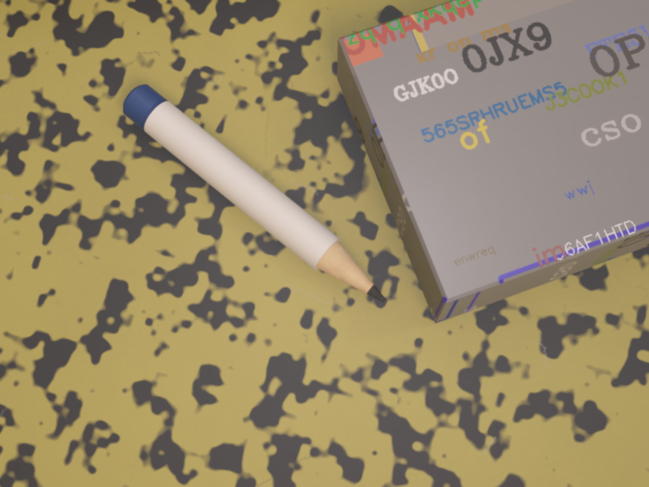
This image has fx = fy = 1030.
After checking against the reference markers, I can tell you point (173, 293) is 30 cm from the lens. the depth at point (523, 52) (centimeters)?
28.8 cm
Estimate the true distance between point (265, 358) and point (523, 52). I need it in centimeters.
11.3 cm
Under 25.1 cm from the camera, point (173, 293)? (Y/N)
N
